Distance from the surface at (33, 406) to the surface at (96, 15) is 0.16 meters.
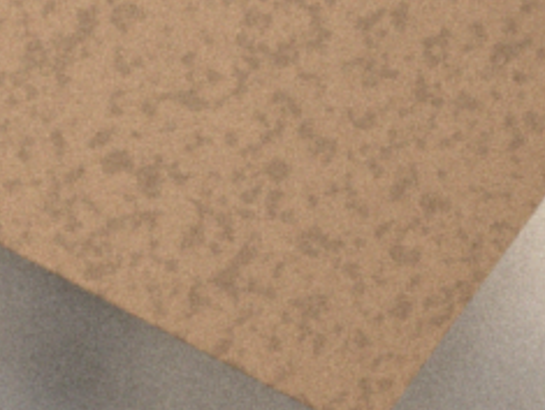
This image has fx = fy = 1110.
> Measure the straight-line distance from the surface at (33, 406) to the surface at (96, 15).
0.16 meters
